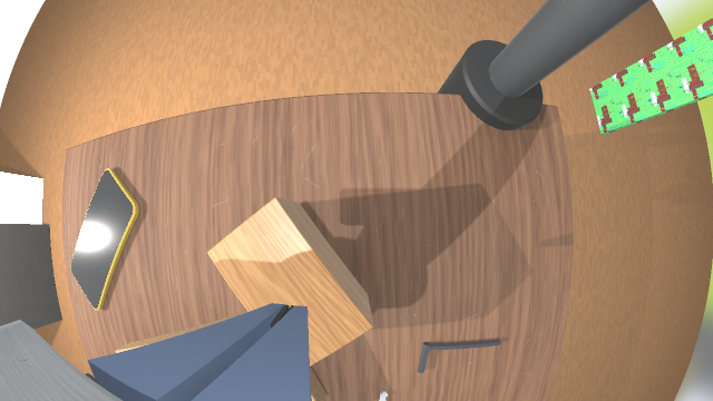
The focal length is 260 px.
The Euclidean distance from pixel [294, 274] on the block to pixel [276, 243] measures 1.9 centimetres.
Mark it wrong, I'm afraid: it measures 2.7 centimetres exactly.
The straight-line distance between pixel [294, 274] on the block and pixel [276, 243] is 2.7 centimetres.
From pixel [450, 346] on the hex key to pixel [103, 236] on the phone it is 51 centimetres.
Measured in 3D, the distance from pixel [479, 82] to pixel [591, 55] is 237.7 centimetres.
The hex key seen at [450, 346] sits 27 centimetres from the camera.
